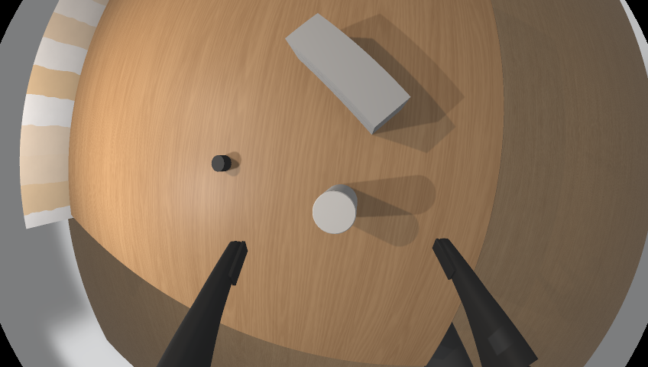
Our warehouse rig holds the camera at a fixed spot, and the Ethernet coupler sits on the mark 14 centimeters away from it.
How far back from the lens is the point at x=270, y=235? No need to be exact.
about 24 centimeters

